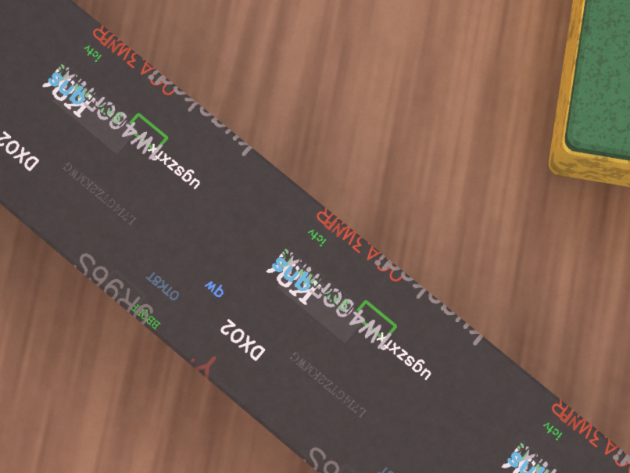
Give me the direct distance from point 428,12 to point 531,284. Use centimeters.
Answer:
Approx. 7.5 centimetres.
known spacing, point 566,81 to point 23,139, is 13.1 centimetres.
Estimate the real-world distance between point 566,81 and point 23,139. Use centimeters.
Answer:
13.1 centimetres.
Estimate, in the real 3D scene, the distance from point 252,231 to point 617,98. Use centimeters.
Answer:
Approx. 9 centimetres.
